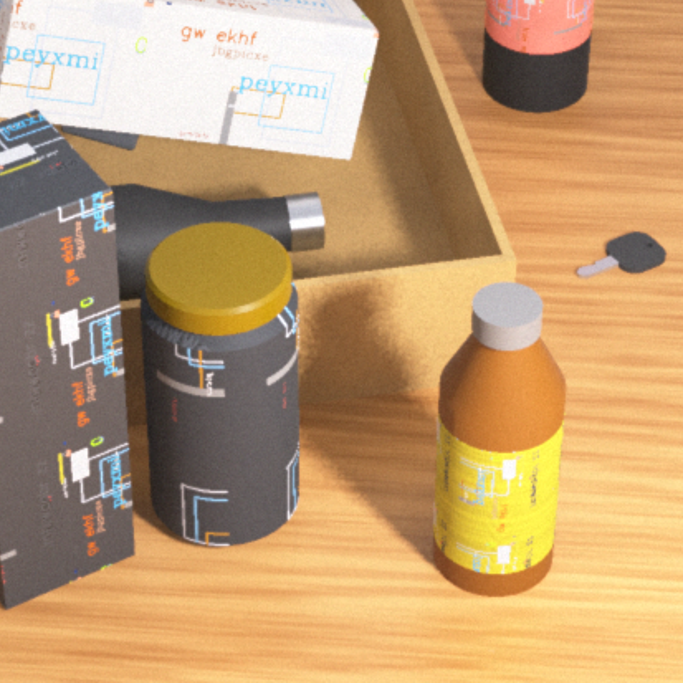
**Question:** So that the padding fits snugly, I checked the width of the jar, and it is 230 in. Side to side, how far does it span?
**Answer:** About 2.7 in, going by the photo. Is 230 in a typo?

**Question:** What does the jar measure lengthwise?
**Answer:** ~6 in.

